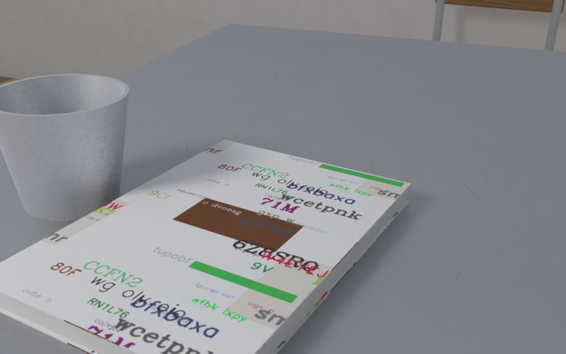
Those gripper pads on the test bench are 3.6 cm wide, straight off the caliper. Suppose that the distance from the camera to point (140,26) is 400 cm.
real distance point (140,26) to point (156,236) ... 374.1 cm
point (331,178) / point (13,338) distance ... 29.7 cm
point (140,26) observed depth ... 400 cm
